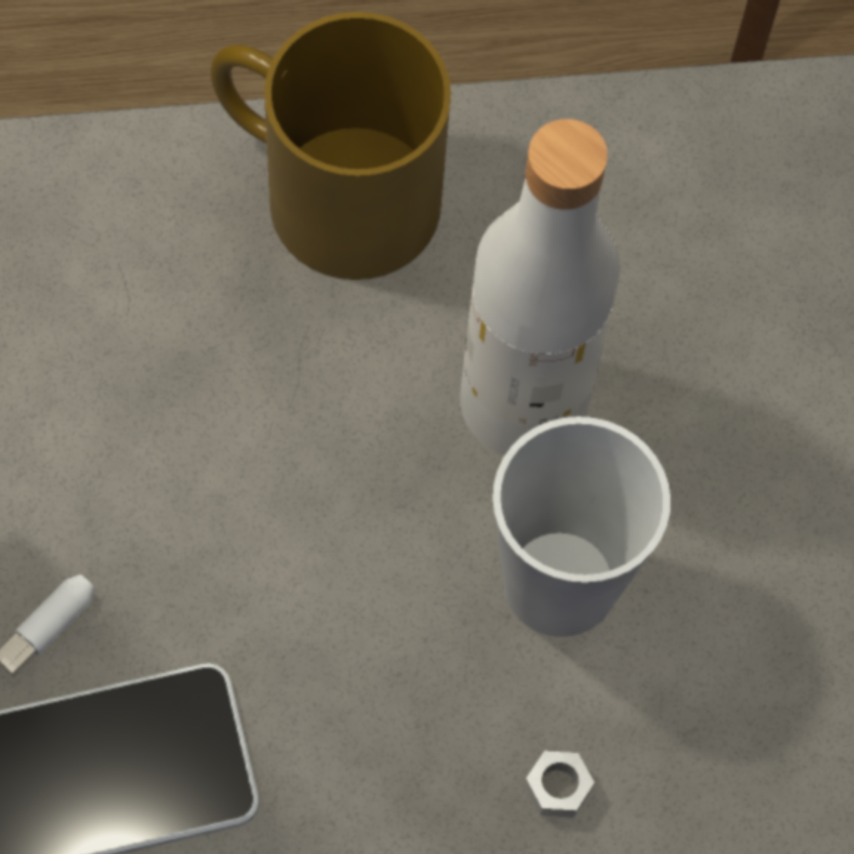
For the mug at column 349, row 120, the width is 8.8 centimetres.
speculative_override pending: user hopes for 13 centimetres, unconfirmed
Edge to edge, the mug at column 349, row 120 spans 8.8 centimetres.
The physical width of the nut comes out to 2.6 centimetres.
